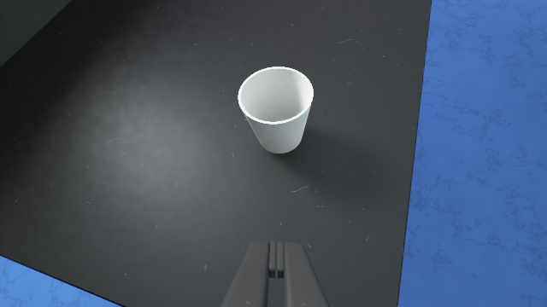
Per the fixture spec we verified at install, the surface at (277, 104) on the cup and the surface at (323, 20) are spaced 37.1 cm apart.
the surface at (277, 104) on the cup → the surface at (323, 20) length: 37.1 cm
